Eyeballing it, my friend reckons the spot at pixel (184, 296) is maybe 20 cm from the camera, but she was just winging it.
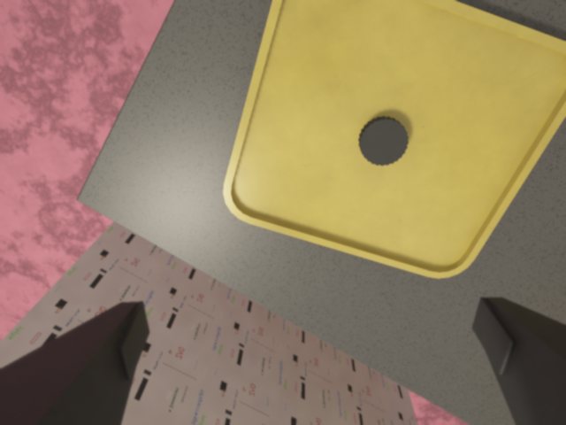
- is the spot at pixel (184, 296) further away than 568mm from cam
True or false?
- true
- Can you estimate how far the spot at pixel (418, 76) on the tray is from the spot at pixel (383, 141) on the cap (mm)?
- 62mm
